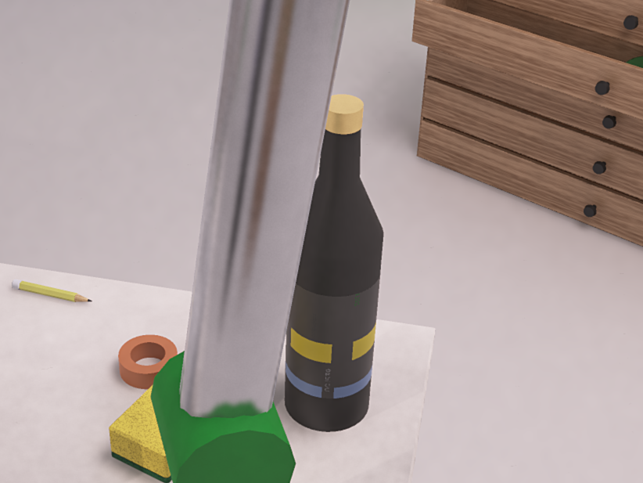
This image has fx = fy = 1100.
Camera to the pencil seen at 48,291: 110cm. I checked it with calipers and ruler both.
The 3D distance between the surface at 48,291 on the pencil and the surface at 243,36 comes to 60.4cm.
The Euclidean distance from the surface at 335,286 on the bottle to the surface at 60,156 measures 184cm.
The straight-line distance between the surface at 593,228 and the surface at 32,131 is 135cm.
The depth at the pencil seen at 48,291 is 110cm.
